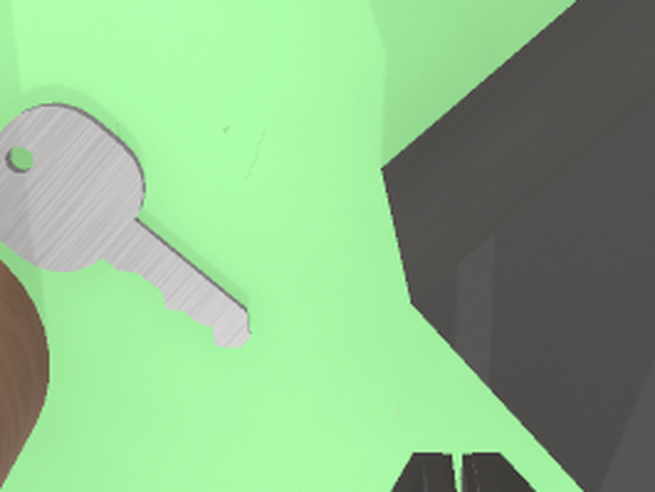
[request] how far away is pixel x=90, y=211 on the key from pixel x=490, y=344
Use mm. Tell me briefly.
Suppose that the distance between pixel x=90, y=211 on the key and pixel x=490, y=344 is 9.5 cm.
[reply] Using the given value, 95 millimeters.
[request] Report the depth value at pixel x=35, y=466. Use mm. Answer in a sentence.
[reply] The depth is 233 millimeters.
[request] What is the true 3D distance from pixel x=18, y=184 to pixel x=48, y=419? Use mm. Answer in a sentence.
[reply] It comes to 47 millimeters.
